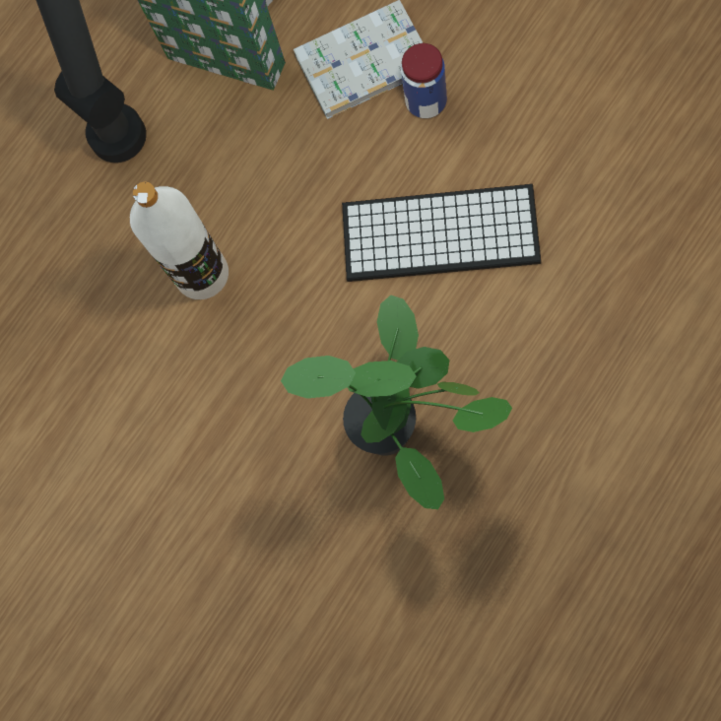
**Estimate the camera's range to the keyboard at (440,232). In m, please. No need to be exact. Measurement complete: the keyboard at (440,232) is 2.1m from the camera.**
2.1m

